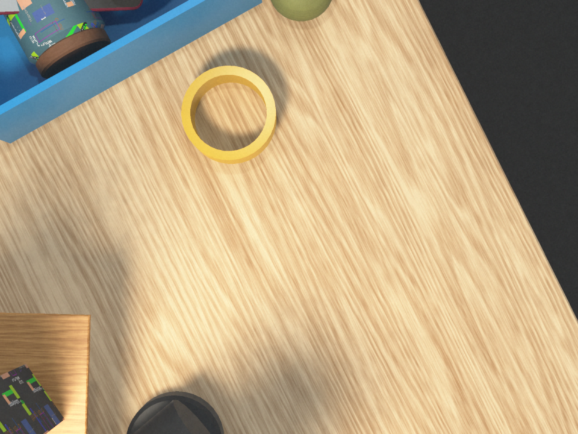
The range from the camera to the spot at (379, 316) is 100.6 cm.
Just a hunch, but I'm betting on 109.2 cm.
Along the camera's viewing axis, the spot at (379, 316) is 100.6 cm out.
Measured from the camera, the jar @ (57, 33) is 92.7 cm away.
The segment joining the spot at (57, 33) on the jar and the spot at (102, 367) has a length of 34 cm.
